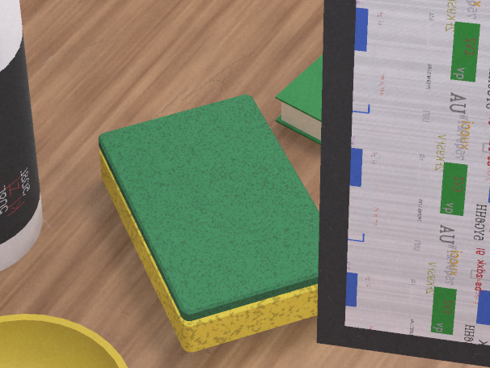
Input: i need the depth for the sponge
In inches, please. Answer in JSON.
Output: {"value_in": 31.2}
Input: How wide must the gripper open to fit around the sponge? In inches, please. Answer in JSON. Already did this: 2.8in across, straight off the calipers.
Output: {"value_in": 2.8}
